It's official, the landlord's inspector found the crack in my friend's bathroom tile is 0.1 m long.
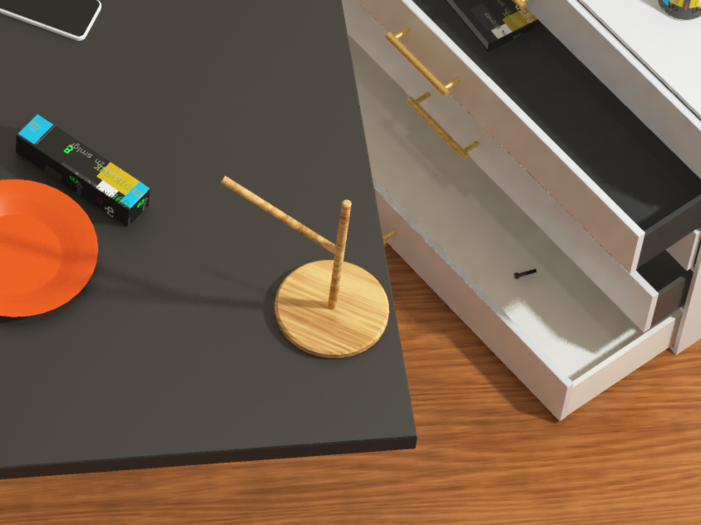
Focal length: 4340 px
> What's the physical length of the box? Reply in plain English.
The longest visible dimension of the box is 0.19 m.
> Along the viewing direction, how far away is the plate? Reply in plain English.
The plate sits 5.56 m from the camera.
